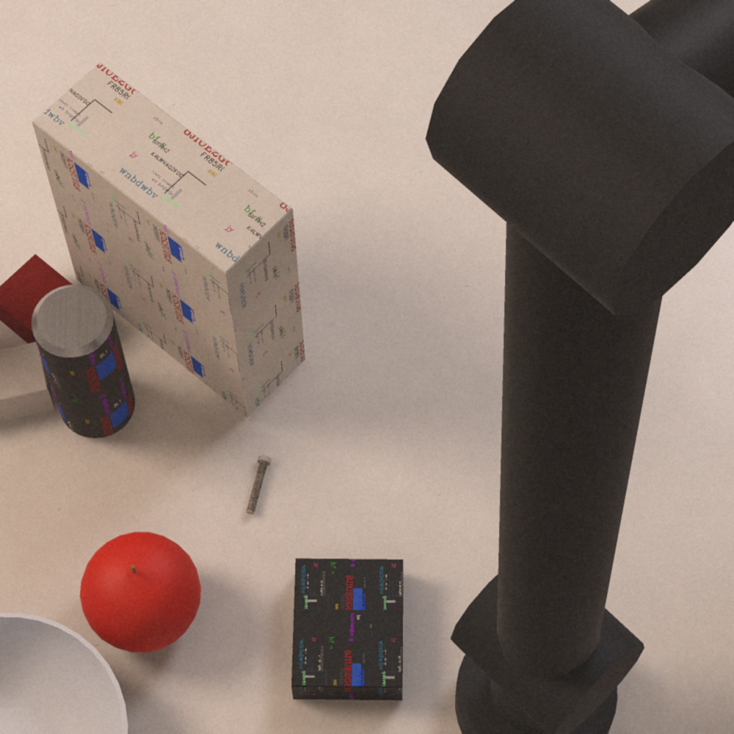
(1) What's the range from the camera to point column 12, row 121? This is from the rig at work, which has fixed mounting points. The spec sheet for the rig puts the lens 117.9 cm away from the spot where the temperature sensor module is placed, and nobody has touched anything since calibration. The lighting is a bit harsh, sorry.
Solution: around 152.6 cm
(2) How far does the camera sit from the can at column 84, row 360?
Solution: around 129.7 cm
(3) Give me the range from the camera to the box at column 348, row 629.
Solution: around 131.2 cm
